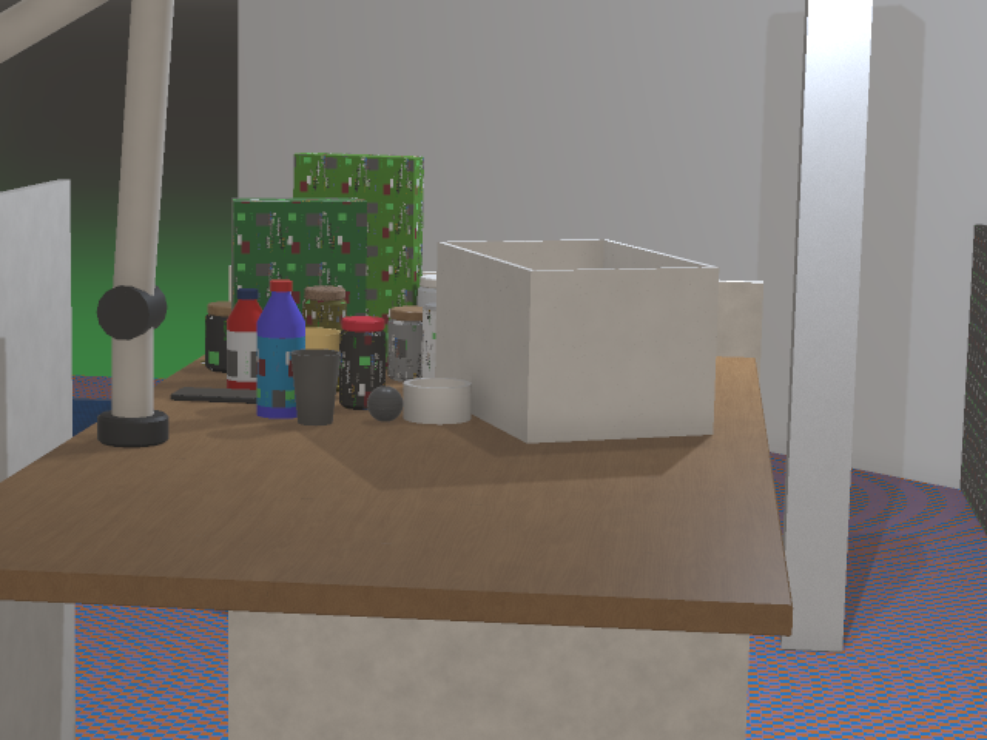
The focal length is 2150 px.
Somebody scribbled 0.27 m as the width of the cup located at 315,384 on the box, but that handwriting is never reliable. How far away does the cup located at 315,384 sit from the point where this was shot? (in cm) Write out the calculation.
Physical size ≈ 5.2 cm
Endpoints: (295, 386), (335, 386)
Size in pixels = 335 − 295 = 40 px
Depth = focal length × physical size ÷ size in pixels = 2150 × 5.2 ÷ 40 = 279.5 cm
